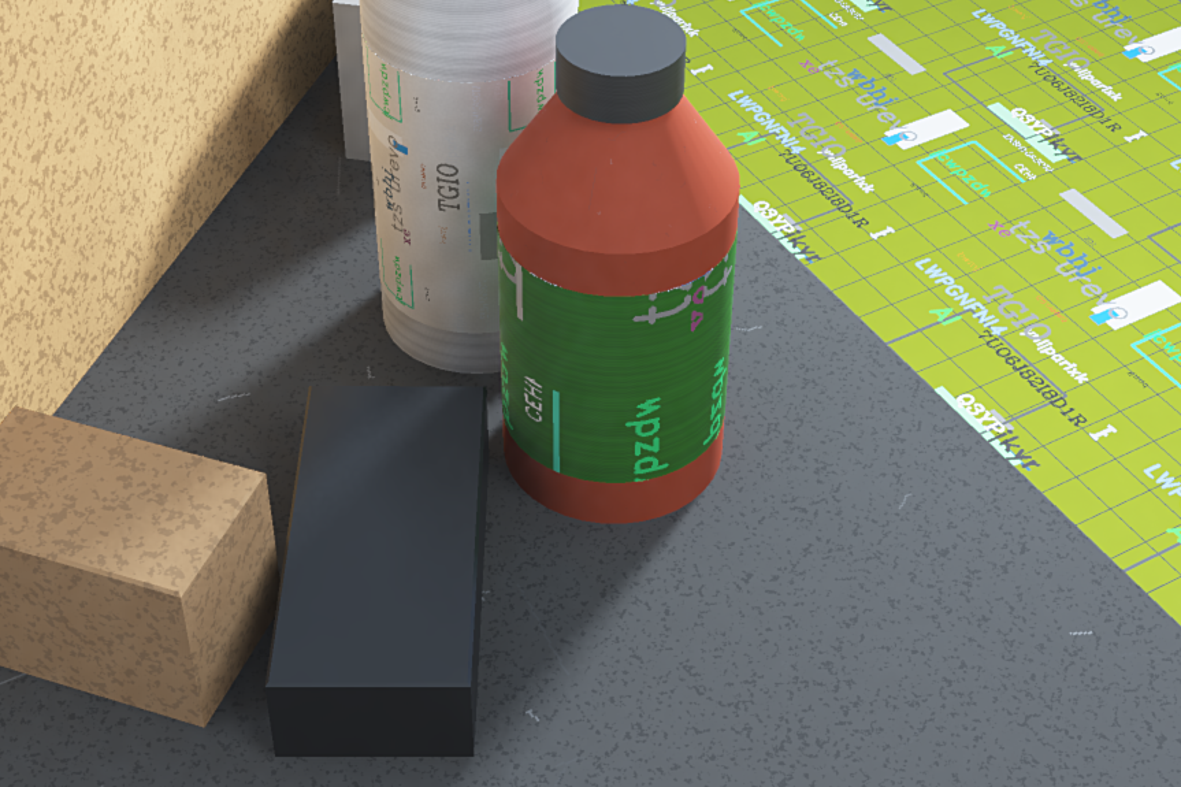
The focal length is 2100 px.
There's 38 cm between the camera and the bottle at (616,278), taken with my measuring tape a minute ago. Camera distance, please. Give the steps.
Distance = 38.0 cm (from the question)
No estimate is needed, so the answer is 38.0 cm.
